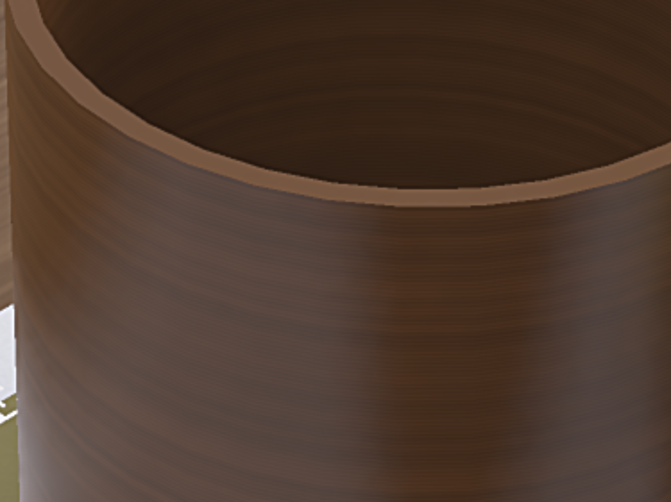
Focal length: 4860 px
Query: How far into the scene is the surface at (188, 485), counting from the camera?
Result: 20.9 inches.
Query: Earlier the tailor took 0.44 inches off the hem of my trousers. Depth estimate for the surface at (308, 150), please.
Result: 23.7 inches.
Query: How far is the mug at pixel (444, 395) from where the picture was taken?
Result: 20.3 inches.
